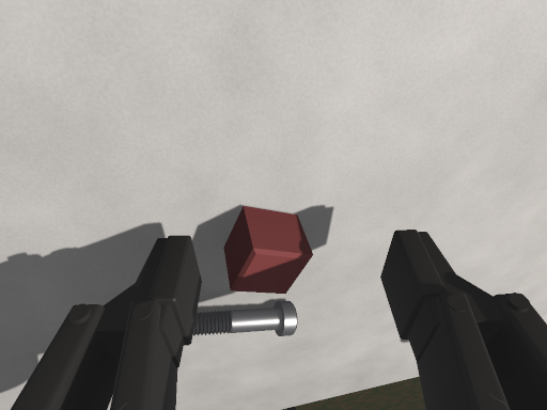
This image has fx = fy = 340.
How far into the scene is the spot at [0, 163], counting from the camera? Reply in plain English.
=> I'd say 87 millimeters.
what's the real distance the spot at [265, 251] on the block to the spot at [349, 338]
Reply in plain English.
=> Roughly 138 millimeters in a straight line.
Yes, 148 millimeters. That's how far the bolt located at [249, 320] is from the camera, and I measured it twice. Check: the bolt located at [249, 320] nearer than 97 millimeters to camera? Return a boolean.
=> false
